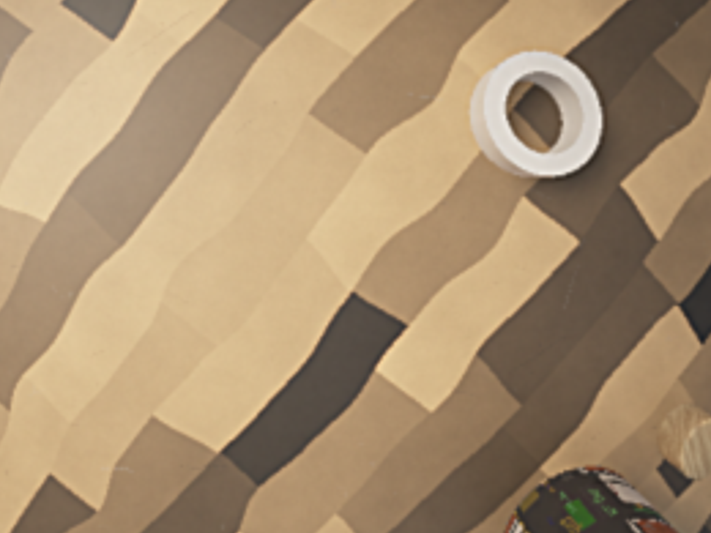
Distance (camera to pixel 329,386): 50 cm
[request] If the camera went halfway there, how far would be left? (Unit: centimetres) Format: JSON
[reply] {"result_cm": 25}
